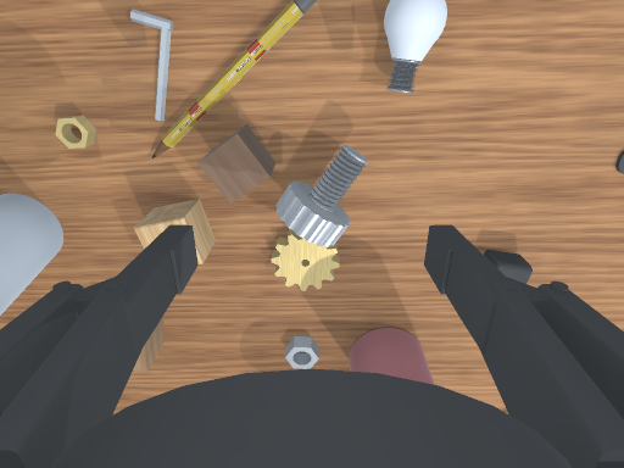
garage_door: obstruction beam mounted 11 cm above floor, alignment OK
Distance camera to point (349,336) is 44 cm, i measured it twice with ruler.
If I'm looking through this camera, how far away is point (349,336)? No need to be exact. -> 44 cm.
